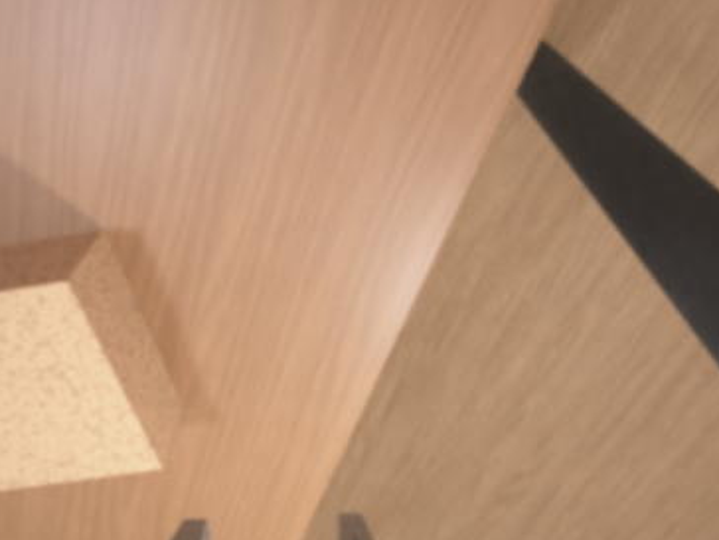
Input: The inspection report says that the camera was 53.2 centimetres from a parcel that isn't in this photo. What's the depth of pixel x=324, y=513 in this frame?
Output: Roughly 172.5 centimetres.
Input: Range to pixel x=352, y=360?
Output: Roughly 47.5 centimetres.
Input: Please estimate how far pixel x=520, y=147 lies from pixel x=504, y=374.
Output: Roughly 54.2 centimetres.
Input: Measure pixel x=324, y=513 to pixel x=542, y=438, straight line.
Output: Roughly 62.7 centimetres.
